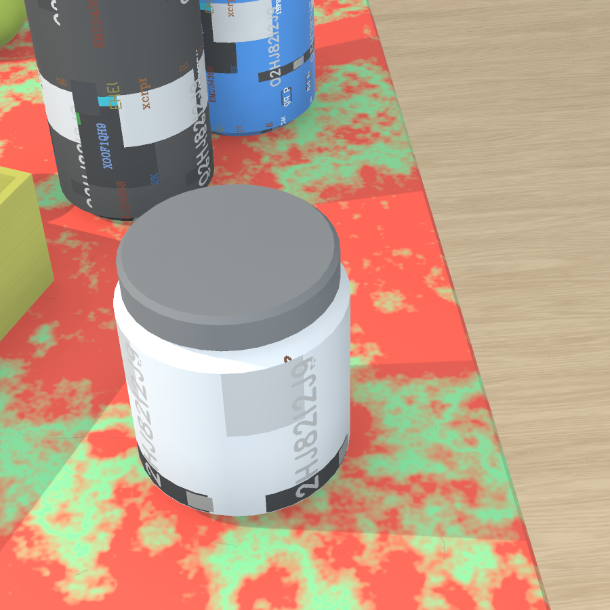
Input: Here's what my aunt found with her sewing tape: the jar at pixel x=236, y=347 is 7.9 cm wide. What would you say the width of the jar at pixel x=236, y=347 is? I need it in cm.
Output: 7.9 cm
